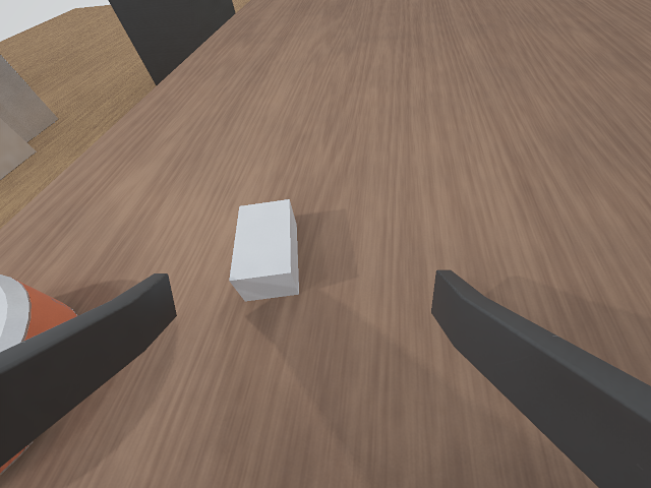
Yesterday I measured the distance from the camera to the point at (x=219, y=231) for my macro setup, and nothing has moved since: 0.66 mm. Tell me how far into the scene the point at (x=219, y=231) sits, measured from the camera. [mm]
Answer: 0.66 mm can't be right. It looks like about 167 mm.
